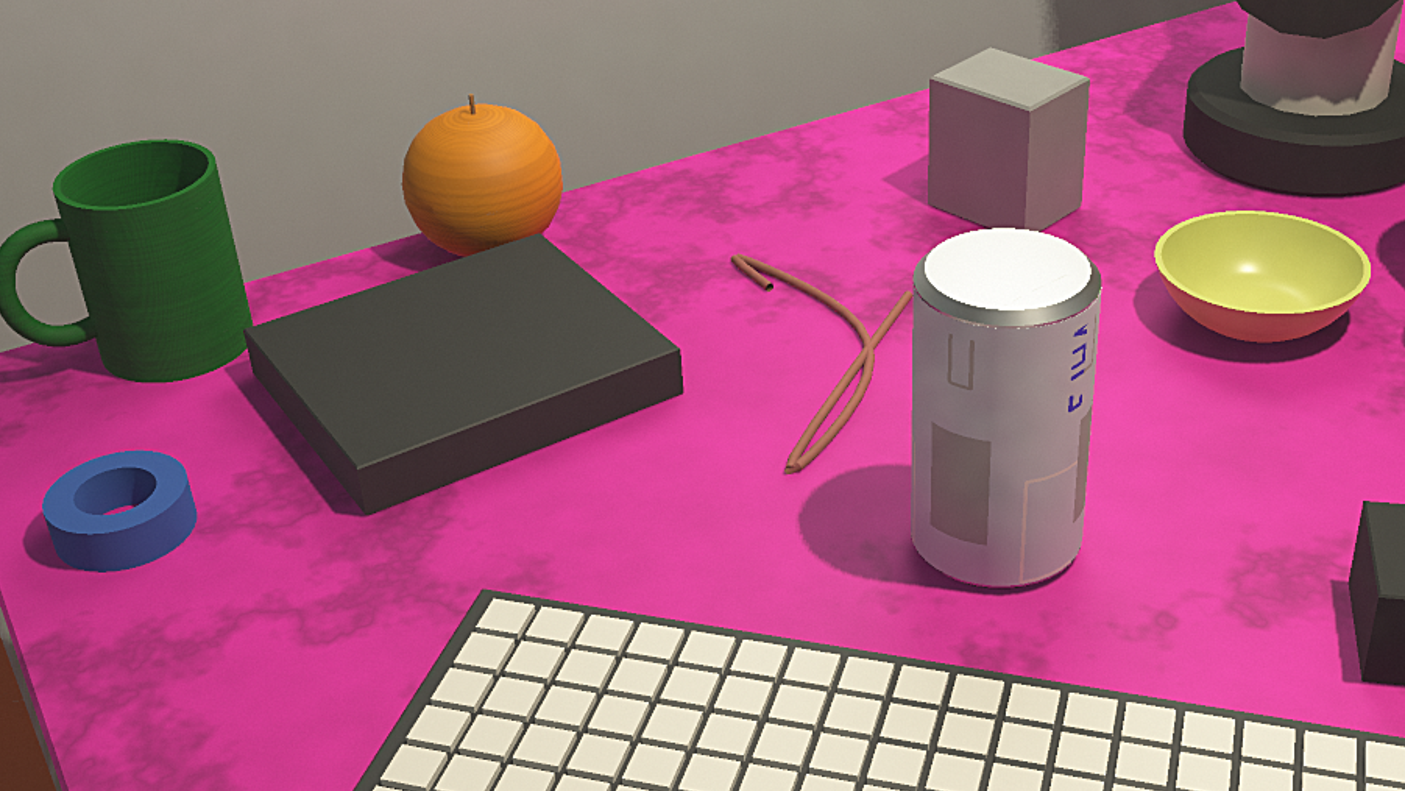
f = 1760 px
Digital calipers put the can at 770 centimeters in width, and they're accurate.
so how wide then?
I think there's been a mix-up: it looks like 6.3 centimeters, not 770 centimeters.
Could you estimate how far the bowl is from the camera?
about 83.8 centimeters
